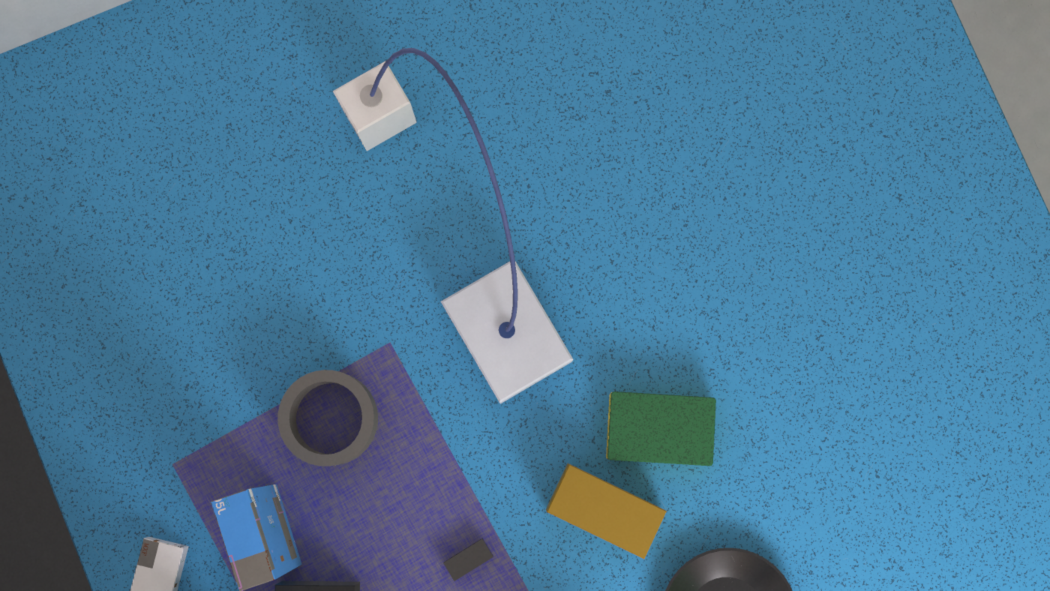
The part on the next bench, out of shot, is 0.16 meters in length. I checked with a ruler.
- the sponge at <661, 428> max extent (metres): 0.11
